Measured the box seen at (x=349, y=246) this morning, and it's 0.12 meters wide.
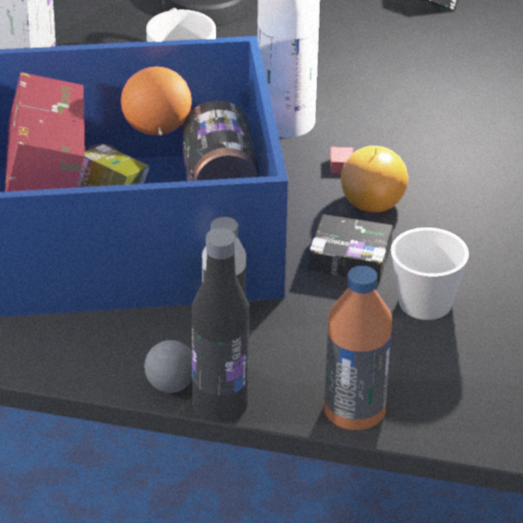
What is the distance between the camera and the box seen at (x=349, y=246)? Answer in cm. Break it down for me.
Real span ≈ 12.0 cm (as stated)
Endpoints: (313, 242), (388, 253)
Apparent span = √((388 − 313)² + (253 − 242)²) = 76 px
Focal length ≈ 2010 px
Distance from the camera = focal length × real span / apparent span = 2010 × 12.0 / 76 = 317.4 cm
